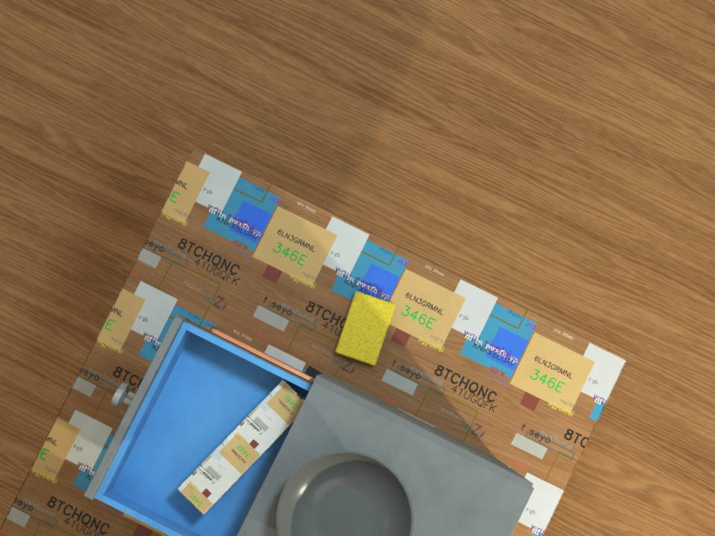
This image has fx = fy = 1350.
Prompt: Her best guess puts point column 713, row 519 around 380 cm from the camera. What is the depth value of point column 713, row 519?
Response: Point column 713, row 519 sits about 289 cm away.

